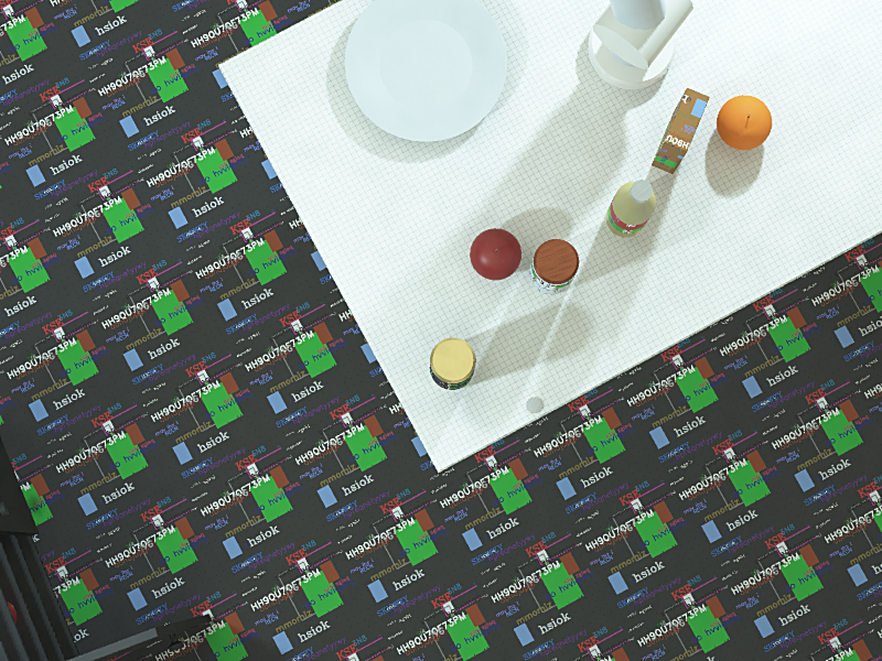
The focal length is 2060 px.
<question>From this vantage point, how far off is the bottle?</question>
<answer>2.92 metres</answer>
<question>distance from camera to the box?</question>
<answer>2.93 metres</answer>
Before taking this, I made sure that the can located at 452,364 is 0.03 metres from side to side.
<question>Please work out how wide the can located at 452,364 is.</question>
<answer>0.03 metres</answer>
